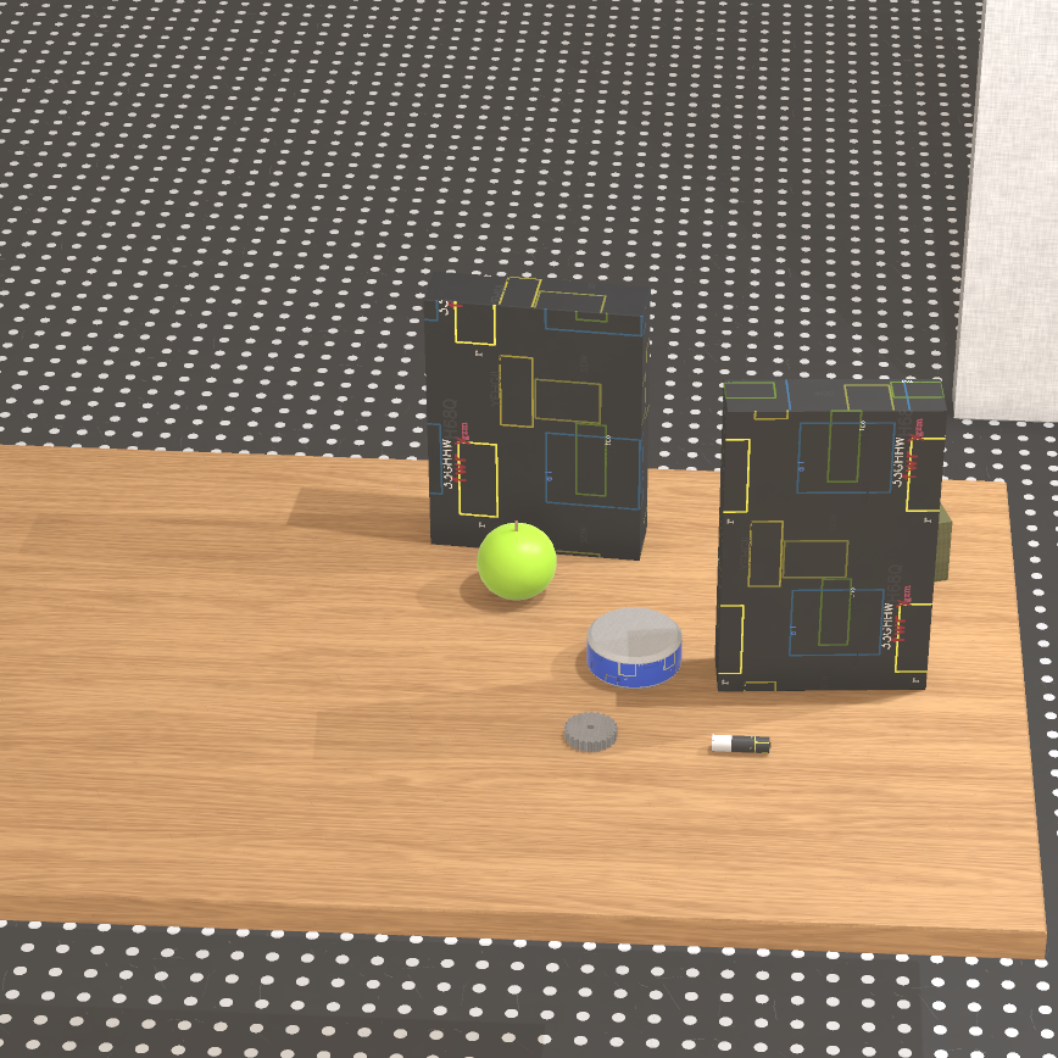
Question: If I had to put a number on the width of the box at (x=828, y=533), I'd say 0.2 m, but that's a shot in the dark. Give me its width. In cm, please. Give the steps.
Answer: Depth ≈ 268.9 cm
Opposite edges: (719, 531), (936, 538)
Span in the image = √((936 - 719)² + (538 - 531)²) = 217 px
Focal length ≈ 3130 px
Physical span = depth × span in the image / focal length = 268.9 × 217 / 3130 = 18.6 cm
